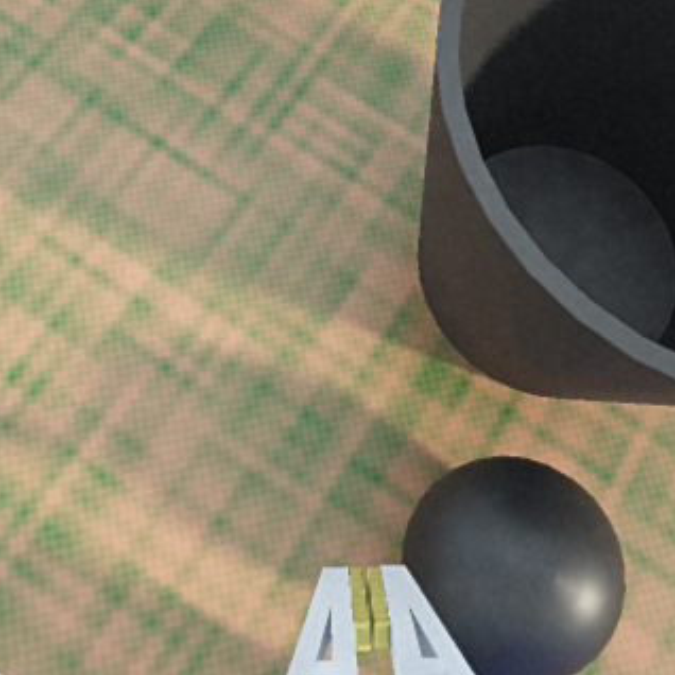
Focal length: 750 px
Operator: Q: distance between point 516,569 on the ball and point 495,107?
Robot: 93 mm
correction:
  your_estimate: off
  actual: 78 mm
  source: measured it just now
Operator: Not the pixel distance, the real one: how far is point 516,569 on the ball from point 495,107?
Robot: 78 mm
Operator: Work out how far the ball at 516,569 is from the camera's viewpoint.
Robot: 102 mm
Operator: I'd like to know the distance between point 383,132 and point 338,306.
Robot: 39 mm
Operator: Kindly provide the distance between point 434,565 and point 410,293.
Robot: 54 mm
